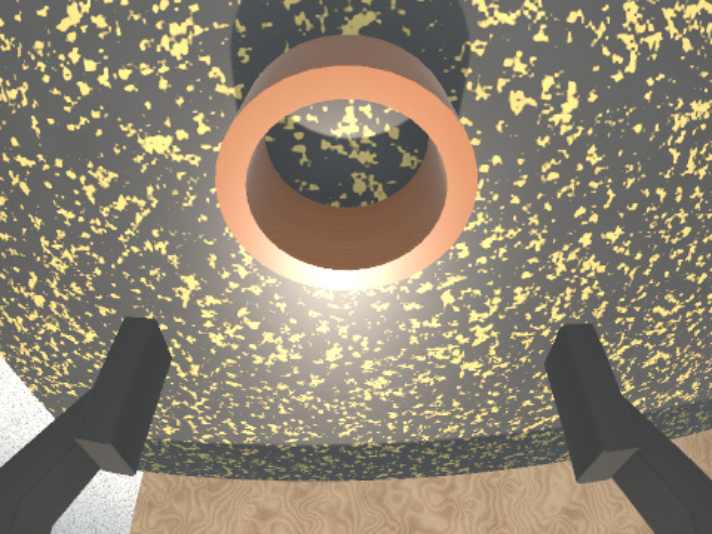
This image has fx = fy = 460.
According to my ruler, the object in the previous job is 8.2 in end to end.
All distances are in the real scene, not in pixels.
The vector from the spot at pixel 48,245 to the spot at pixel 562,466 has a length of 25.9 in.
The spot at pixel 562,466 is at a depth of 22.5 in.
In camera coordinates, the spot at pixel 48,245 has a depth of 9.6 in.
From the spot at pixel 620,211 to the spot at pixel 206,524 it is 23.5 in.
